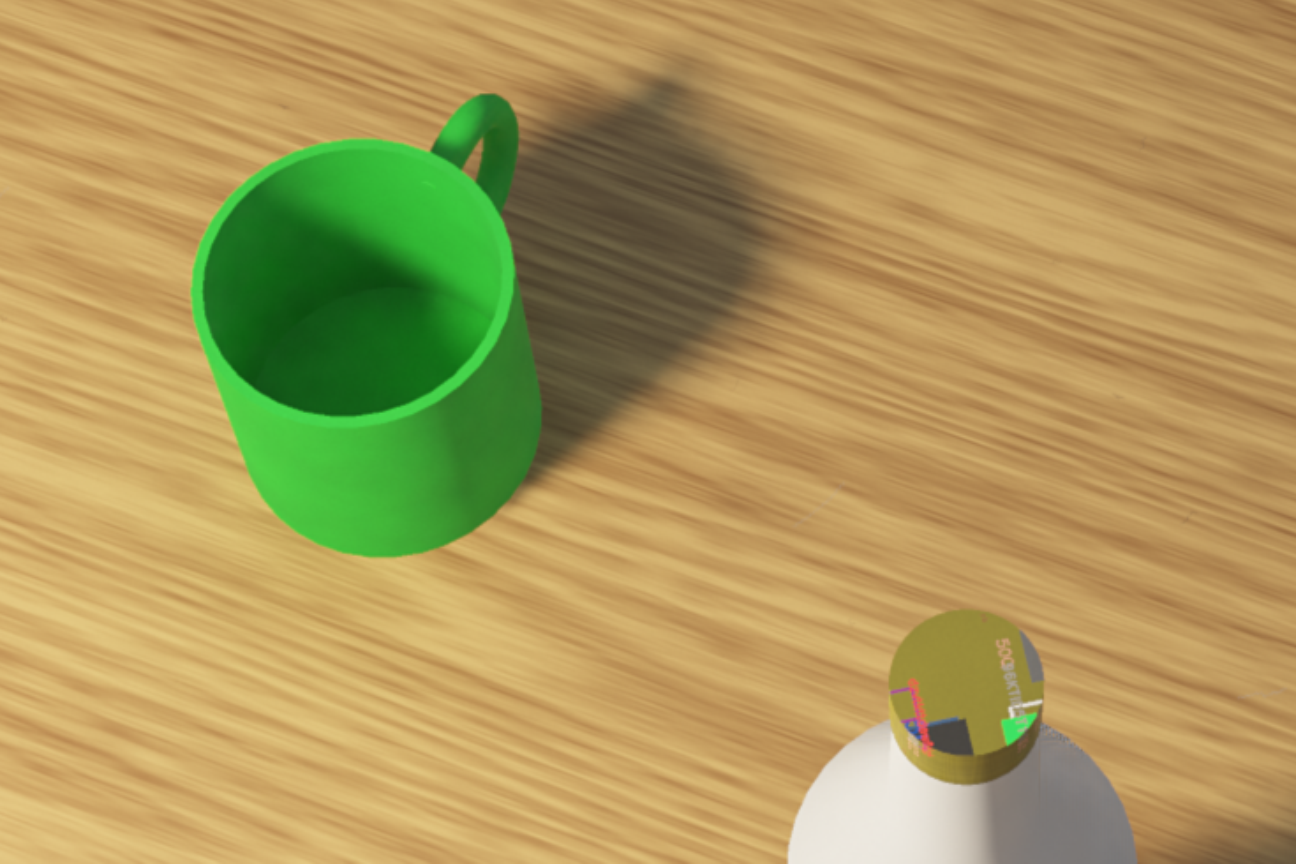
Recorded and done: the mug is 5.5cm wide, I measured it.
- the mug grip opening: 5.5cm.
